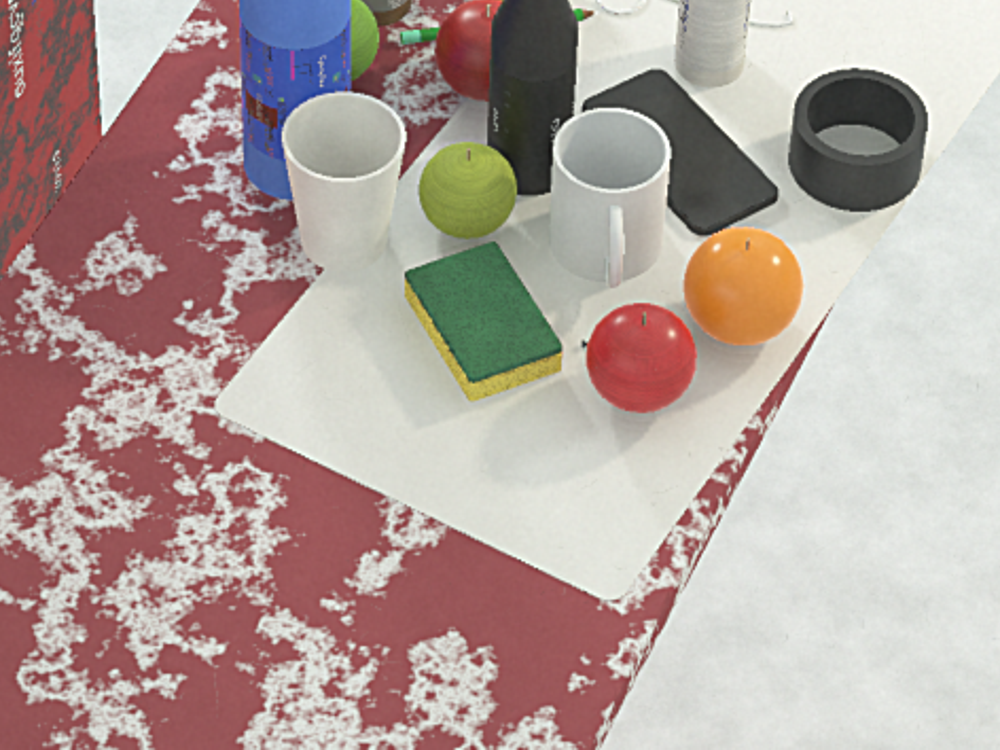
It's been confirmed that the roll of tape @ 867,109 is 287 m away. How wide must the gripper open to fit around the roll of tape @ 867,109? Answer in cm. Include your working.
287 m can't be right, so I'll go by the picture.
Depth ≈ 286.9 cm
Endpoints: (791, 132), (925, 147)
Apparent size = √((925 - 791)² + (147 - 132)²) = 135 px
Focal length ≈ 4110 px
True size = depth · apparent size / focal length = 286.9 · 135 / 4110 = 9.4 cm
